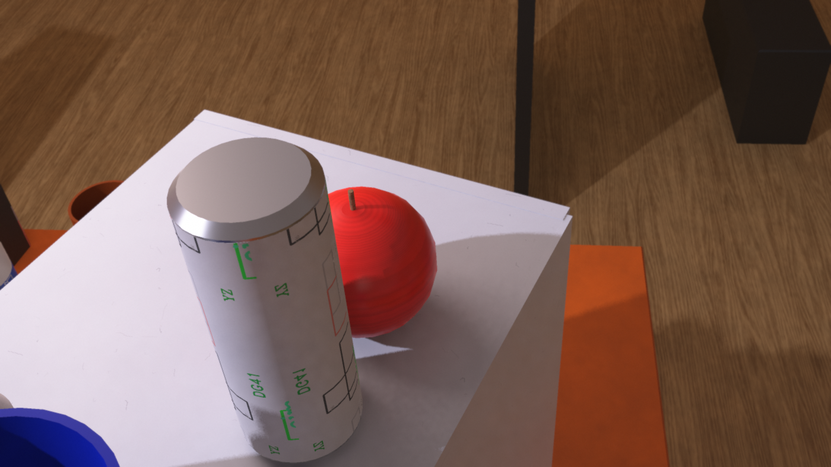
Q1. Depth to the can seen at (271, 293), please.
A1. Somewhere near 28.9 centimetres.

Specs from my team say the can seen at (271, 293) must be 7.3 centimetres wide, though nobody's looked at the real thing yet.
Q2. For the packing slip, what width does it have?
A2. 5.1 centimetres wide.

